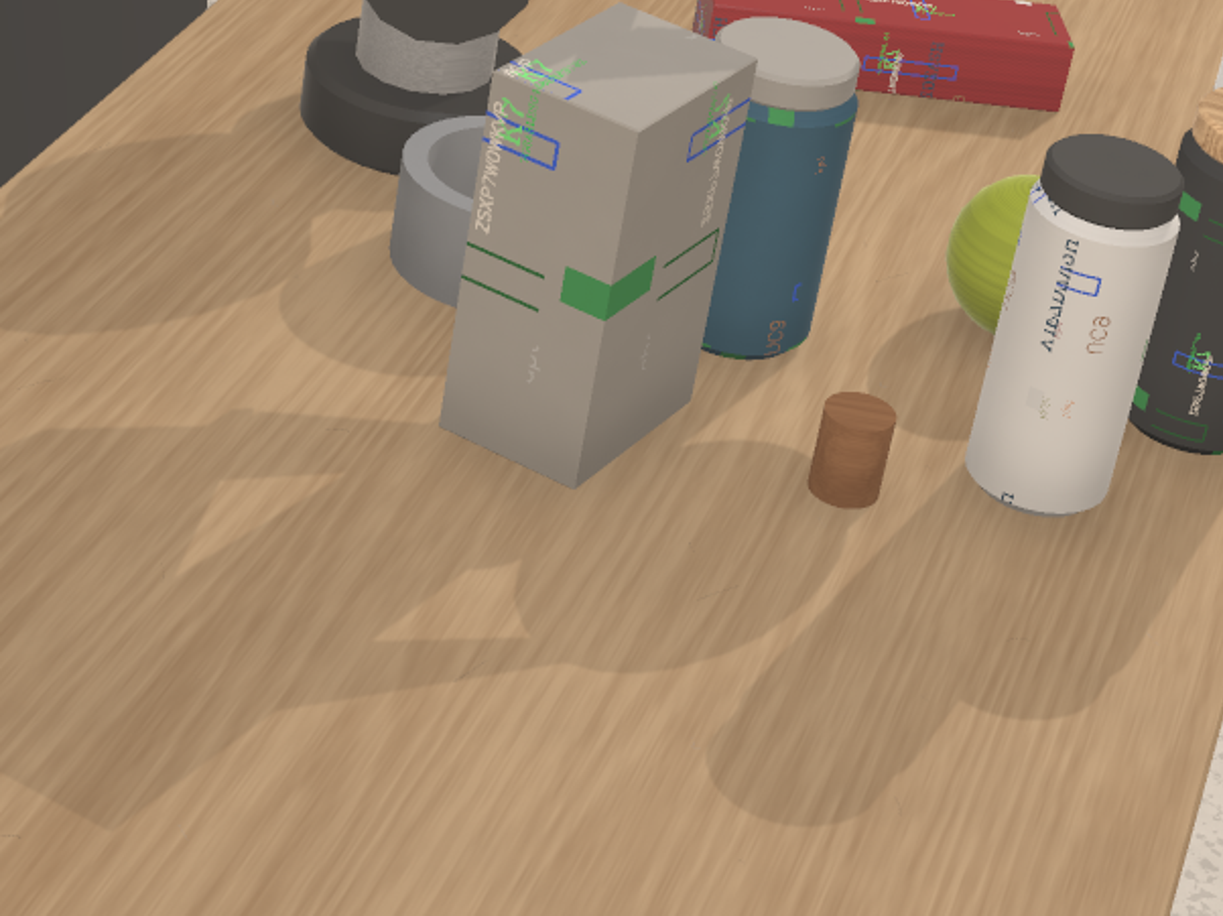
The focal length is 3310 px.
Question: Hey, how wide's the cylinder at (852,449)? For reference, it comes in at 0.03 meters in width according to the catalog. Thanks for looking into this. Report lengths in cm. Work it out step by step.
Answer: Real size = 3.0 cm (as stated)
So the width is 3.0 cm.
